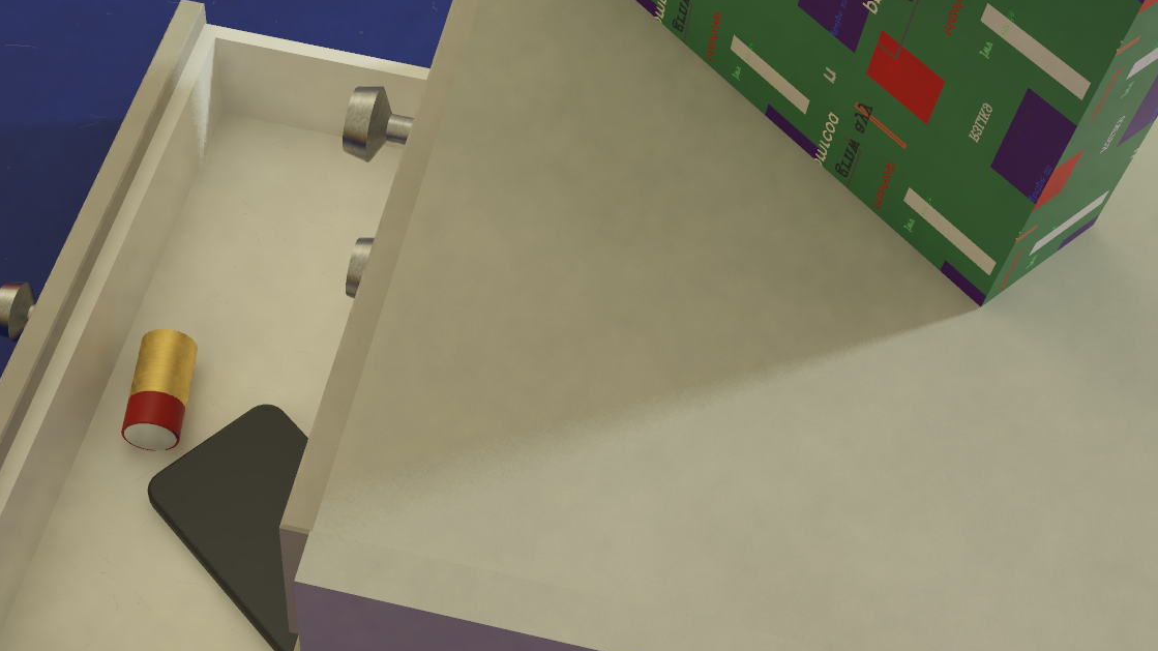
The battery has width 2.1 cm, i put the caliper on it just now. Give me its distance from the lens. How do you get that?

Actual size = 2.1 cm (your figure)
Edges: (133, 383), (187, 396)
Size in the image = sqrt((187 - 133)**2 + (396 - 383)**2) = 56 px
Focal length ~ 1610 px
Depth = focal length * actual size / size in the image = 1610 * 2.1 / 56 = 60.4 cm
